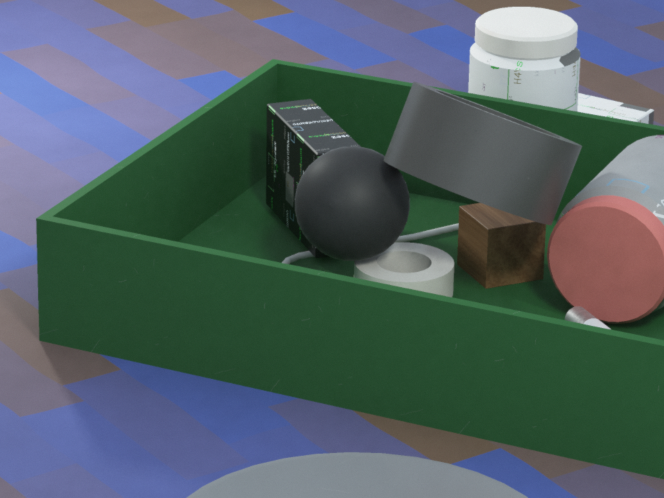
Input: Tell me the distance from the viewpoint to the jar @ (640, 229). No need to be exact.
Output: 1.6 meters
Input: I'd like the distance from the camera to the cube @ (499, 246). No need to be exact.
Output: 1.7 meters
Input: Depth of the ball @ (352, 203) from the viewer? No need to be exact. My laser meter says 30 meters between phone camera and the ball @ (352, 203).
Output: That 30 meters doesn't fit this picture. I'd estimate 1.6 meters.
